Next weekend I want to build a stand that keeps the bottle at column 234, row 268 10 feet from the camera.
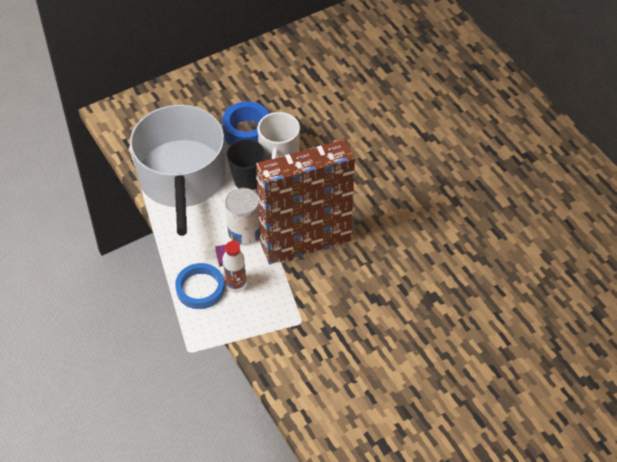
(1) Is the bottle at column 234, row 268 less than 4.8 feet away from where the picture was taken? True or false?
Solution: false
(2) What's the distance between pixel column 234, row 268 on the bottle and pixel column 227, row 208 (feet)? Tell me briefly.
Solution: Roughly 0.5 feet in a straight line.
